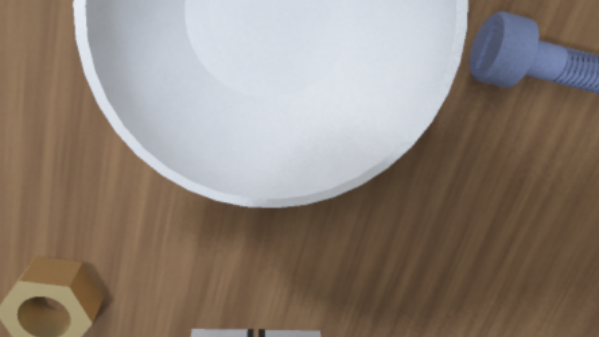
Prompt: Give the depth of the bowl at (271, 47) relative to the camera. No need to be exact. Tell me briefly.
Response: 18cm from the camera.

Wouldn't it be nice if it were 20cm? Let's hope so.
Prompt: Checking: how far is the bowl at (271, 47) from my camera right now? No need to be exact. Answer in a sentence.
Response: The camera is 18cm from the bowl at (271, 47).

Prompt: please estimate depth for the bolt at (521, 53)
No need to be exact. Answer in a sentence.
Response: The bolt at (521, 53) sits about 17cm away.

